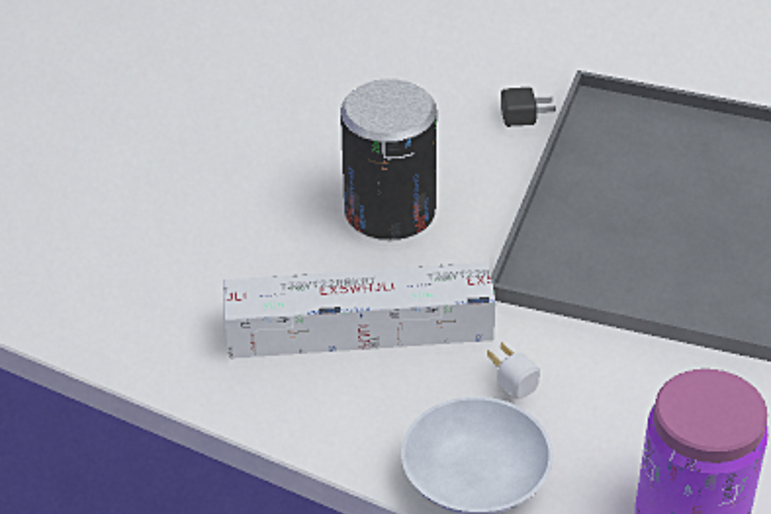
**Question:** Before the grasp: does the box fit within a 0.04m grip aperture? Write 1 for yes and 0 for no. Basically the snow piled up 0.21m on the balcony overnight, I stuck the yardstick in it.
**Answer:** 0.

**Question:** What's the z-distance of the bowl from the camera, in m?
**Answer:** 1.28m.

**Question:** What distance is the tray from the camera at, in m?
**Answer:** 1.44m.

